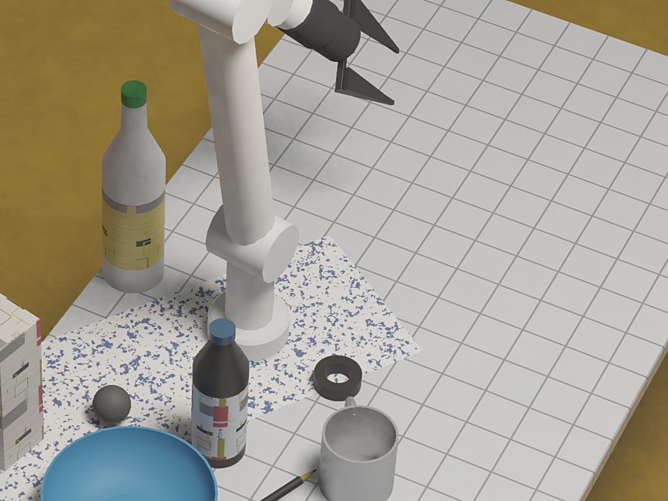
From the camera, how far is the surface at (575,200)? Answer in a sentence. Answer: It's about 11.5 feet away.
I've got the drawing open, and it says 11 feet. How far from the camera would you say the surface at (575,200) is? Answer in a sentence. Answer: It's 11 feet away.
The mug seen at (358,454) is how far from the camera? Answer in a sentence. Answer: The depth is 10 feet.
